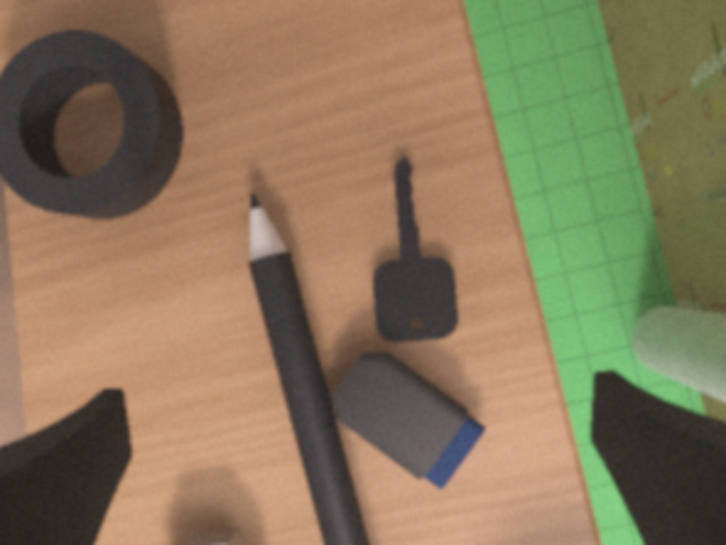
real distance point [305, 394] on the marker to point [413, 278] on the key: 1.8 inches
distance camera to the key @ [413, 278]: 8 inches
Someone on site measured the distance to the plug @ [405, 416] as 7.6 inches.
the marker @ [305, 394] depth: 7.6 inches
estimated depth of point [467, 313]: 7.9 inches
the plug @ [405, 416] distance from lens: 7.6 inches
